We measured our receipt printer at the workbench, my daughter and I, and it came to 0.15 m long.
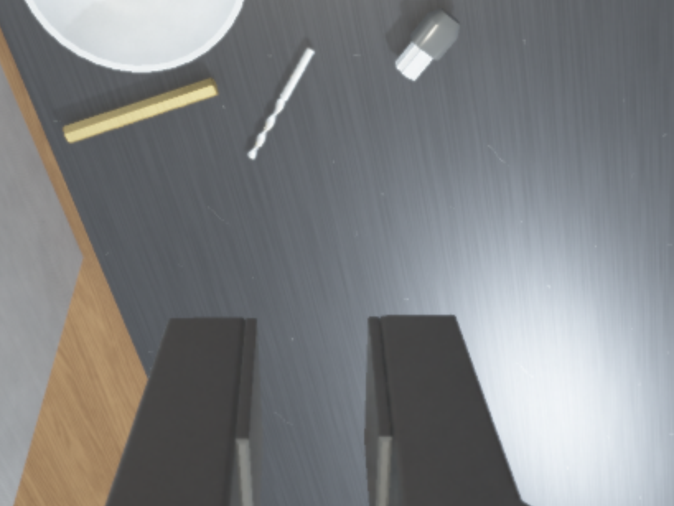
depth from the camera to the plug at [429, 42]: 0.463 m
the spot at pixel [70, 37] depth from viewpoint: 0.441 m
